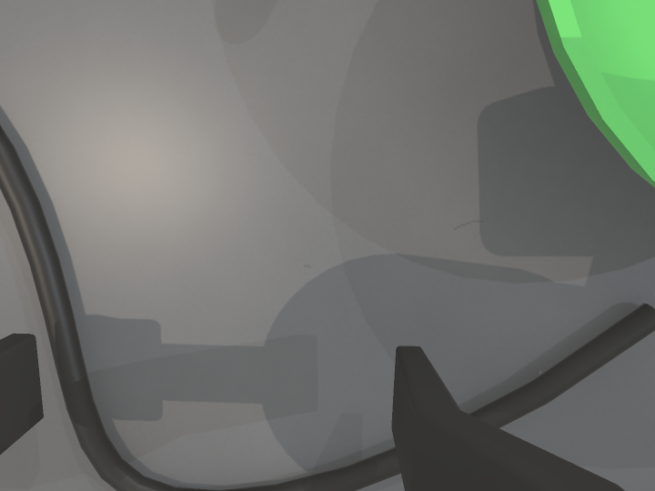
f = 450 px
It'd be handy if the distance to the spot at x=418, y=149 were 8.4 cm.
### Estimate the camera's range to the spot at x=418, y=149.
10.8 cm.

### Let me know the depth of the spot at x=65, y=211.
11.2 cm.

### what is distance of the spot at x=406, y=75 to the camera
10.6 cm.

